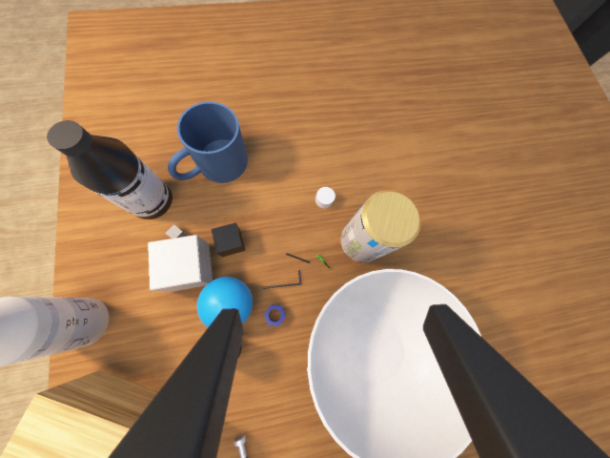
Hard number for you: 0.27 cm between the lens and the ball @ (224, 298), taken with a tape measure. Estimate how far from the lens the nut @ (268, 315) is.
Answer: 35.1 cm
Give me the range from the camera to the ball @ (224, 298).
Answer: That 0.27 cm doesn't fit this picture. I'd estimate 30.3 cm.
